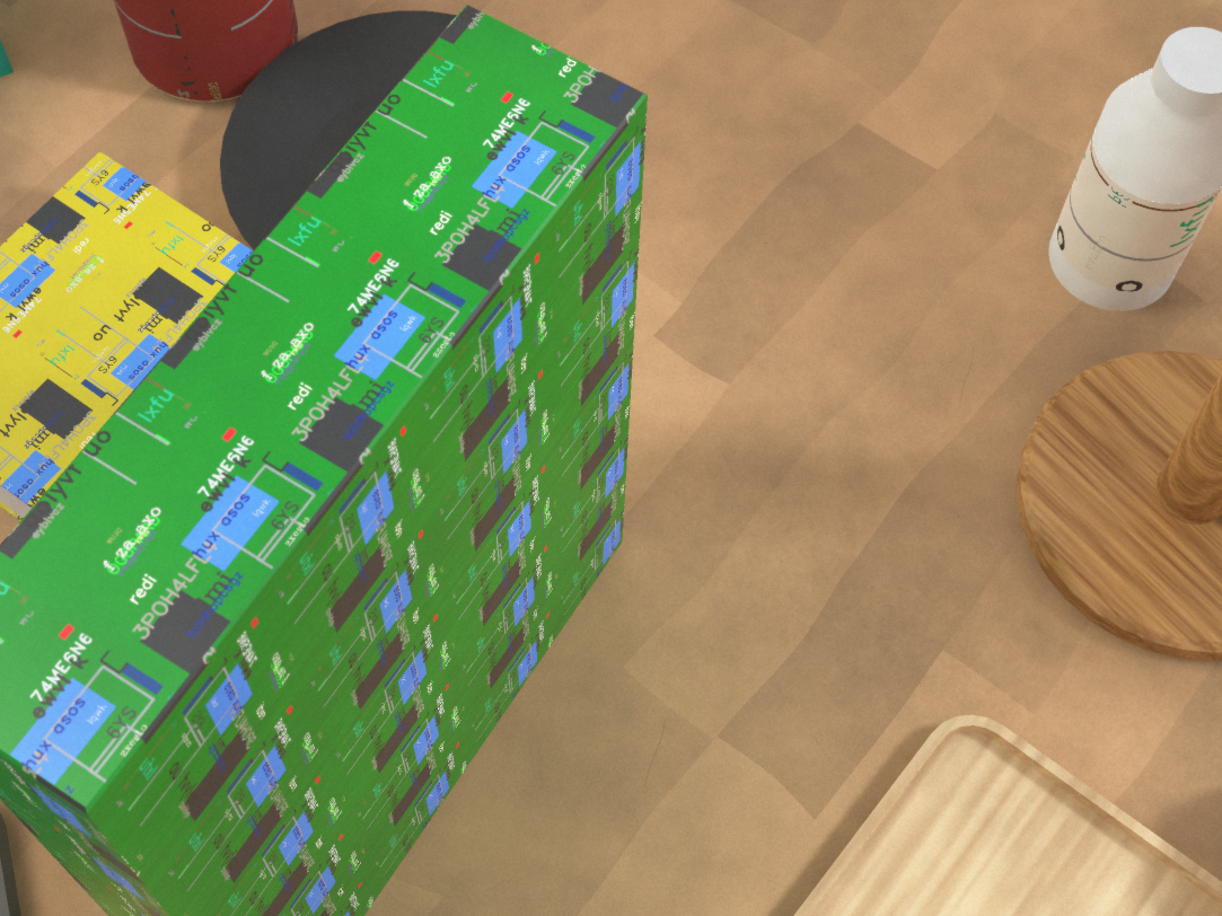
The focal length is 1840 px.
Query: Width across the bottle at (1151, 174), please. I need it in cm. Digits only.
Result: 5.1
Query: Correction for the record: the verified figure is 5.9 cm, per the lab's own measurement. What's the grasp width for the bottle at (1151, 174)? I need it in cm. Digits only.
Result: 5.9
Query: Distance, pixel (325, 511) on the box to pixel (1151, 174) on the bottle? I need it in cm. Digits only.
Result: 45.6
